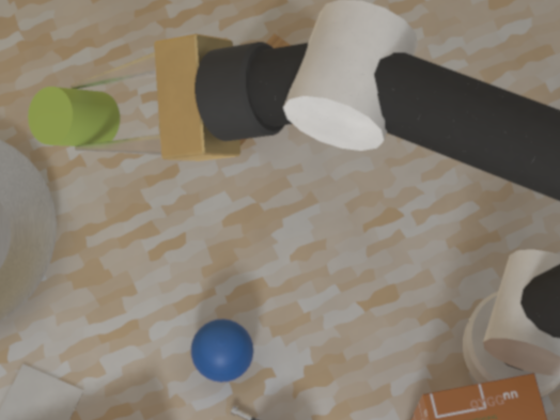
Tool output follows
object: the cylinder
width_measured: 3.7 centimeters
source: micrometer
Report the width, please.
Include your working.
True size ~ 3.7 cm (from the question)
There's nothing to calculate: the width is 3.7 cm.
